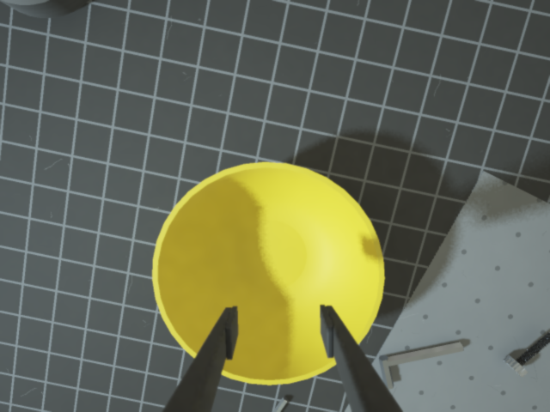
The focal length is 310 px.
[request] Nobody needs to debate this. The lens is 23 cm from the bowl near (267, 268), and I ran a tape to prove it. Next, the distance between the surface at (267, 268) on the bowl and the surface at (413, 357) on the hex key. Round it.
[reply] 13 cm
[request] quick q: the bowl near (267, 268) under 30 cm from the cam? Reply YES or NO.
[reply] YES
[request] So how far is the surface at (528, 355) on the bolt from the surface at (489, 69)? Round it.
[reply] 21 cm
